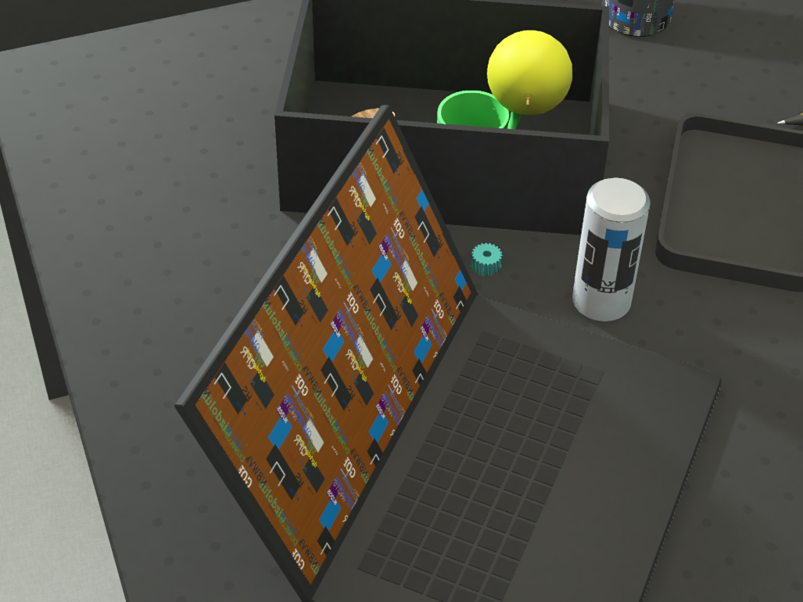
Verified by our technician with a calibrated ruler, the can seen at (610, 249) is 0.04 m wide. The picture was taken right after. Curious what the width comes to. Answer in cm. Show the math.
Real span ~ 4.0 cm (from the question)
No estimate is needed, so the answer is 4.0 cm.
